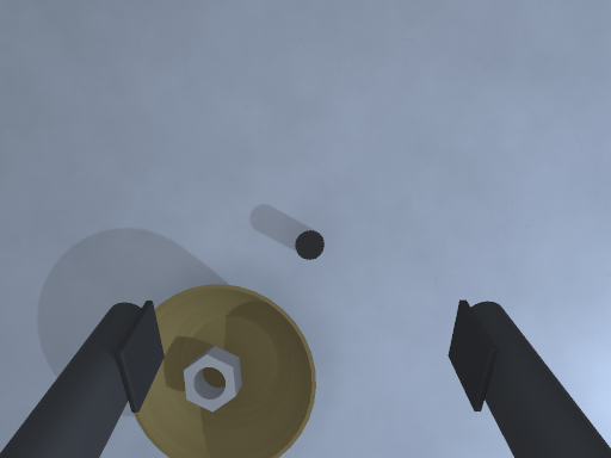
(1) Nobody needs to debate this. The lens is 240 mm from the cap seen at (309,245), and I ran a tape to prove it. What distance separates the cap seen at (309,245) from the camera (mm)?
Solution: You said it's 240 mm.
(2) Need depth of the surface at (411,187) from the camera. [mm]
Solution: That's 251 mm.
